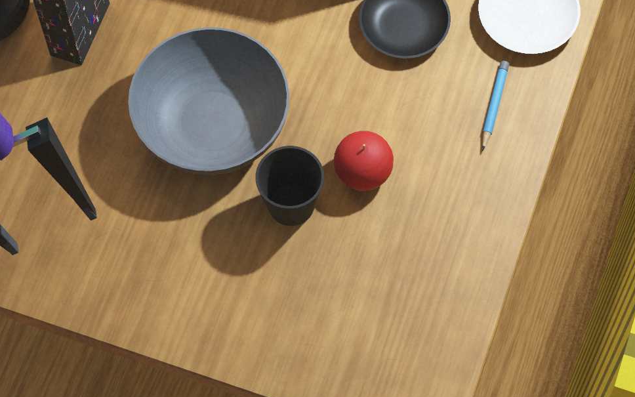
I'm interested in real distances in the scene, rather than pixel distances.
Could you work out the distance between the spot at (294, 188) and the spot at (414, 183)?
Approximately 0.14 meters.
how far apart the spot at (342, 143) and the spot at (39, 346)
Approximately 1.11 meters.
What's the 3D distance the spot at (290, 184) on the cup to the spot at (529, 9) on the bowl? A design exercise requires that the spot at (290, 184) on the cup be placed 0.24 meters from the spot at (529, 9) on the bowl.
Approximately 0.37 meters.
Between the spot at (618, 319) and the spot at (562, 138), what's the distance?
Approximately 1.29 meters.
